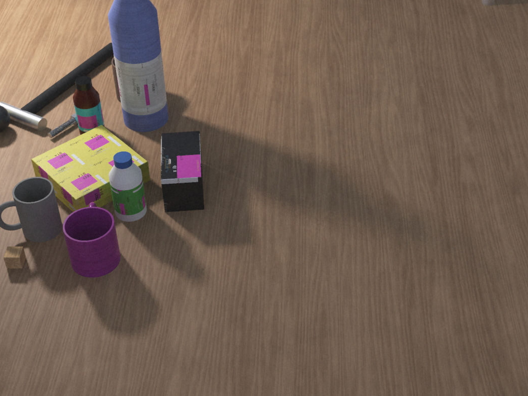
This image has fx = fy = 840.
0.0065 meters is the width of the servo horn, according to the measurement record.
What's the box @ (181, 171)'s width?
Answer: 0.07 meters
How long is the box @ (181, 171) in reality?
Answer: 0.14 meters
